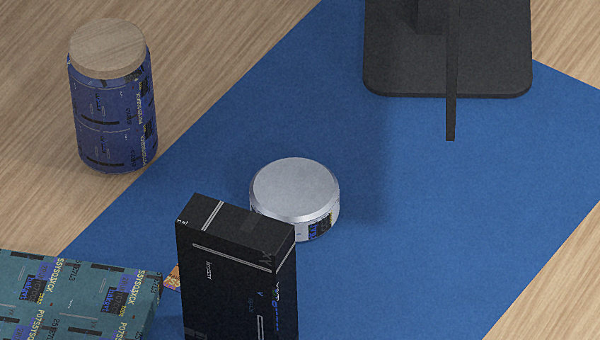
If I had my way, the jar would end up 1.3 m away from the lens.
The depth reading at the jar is 2.23 m.
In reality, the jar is 0.08 m wide.
